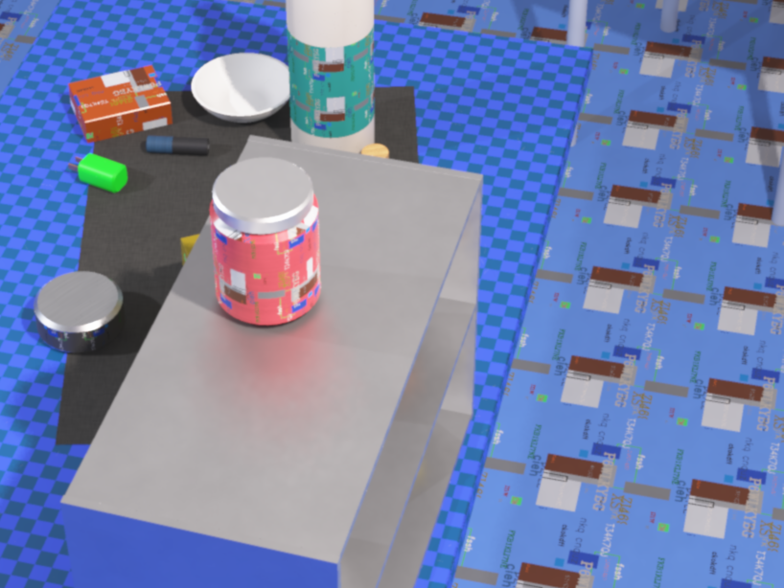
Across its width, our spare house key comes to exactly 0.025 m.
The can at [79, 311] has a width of 0.08 m.
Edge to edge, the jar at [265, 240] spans 0.08 m.
